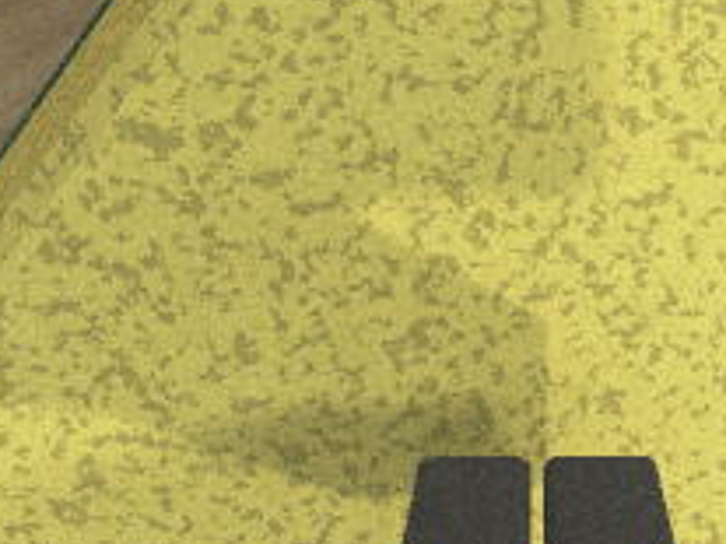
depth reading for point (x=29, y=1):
0.151 m
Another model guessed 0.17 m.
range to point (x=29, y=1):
0.151 m
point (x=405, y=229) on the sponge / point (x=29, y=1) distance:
0.053 m
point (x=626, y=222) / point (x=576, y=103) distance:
0.012 m
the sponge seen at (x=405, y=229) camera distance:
0.12 m
